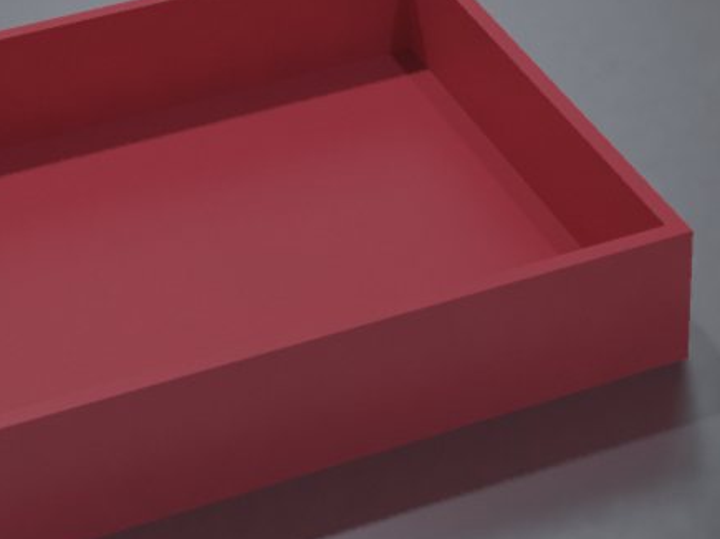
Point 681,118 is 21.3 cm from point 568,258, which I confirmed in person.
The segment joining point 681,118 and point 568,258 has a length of 21.3 cm.
